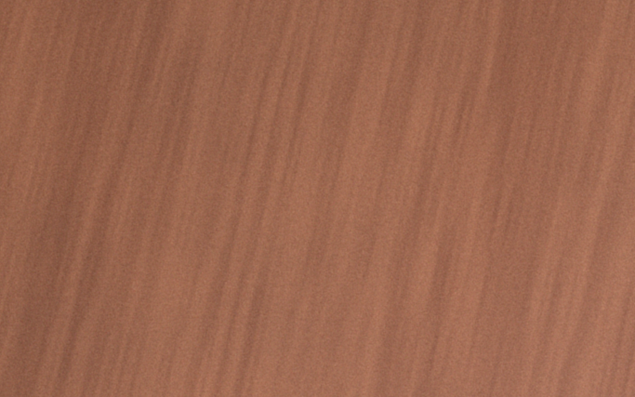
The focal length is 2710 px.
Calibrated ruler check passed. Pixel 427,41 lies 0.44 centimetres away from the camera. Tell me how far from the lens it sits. That 0.44 centimetres doesn't fit this picture. I'd estimate 38.6 centimetres.
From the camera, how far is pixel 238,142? 38.2 centimetres.
